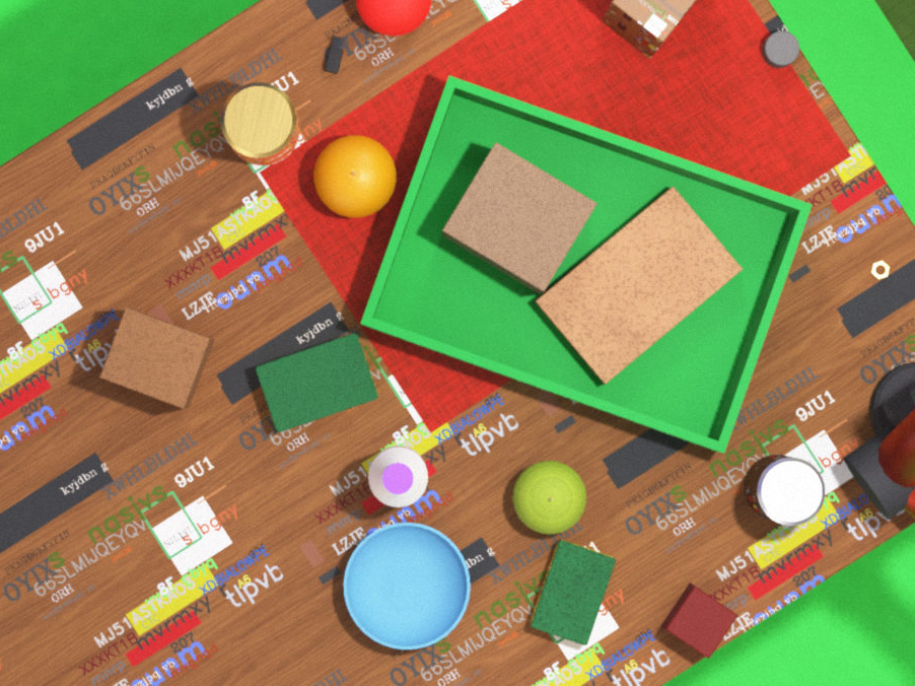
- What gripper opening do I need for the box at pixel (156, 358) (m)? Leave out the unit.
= 0.09
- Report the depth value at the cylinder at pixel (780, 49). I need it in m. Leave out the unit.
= 2.98
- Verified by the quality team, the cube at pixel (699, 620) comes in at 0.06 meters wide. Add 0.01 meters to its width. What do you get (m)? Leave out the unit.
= 0.07
